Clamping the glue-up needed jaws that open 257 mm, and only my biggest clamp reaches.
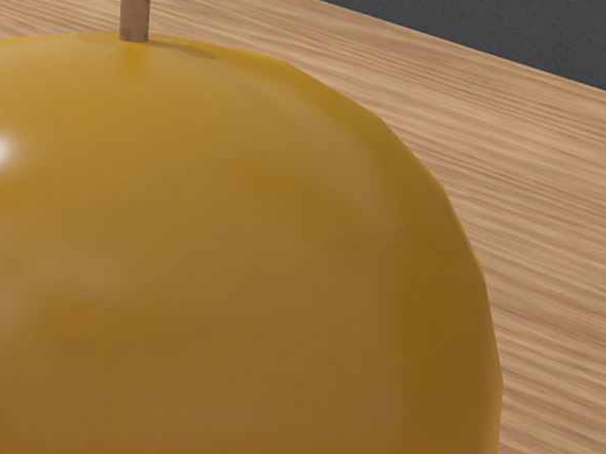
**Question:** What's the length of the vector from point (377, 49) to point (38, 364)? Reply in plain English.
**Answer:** It's about 435 mm.

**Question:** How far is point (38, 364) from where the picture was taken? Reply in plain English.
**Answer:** Point (38, 364) sits about 377 mm away.

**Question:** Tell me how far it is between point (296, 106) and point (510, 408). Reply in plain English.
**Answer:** 159 mm

